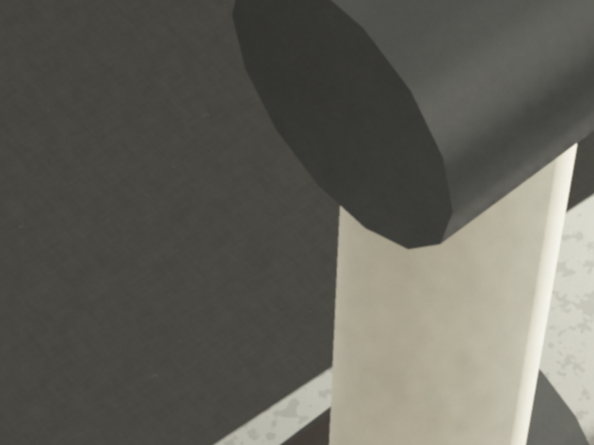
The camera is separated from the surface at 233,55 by 2555 mm.
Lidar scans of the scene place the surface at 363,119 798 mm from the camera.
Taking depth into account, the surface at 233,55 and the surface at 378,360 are 1467 mm apart.
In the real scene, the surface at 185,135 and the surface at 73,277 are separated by 170 mm, point to point.
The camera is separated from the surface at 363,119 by 798 mm.
